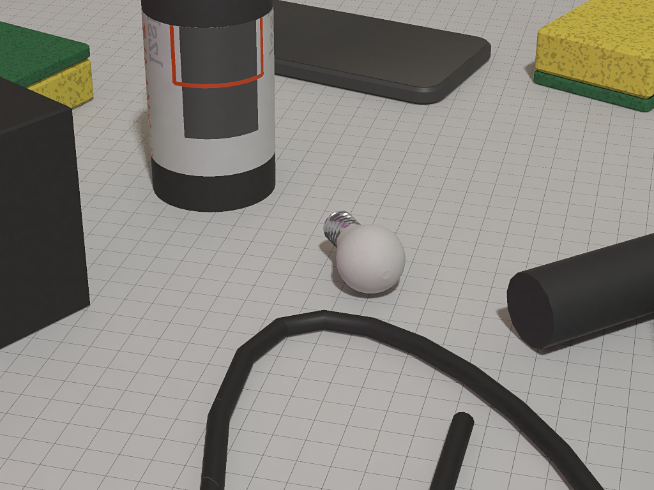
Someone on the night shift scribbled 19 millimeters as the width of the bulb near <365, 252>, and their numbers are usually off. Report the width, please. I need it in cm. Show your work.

Distance ≈ 45.1 cm
Endpoints: (348, 285), (372, 224)
Apparent size = √((372 − 348)² + (285 − 224)²) = 66 px
Focal length ≈ 1360 px
True size = distance × apparent size / focal length = 45.1 × 66 / 1360 = 2.2 cm
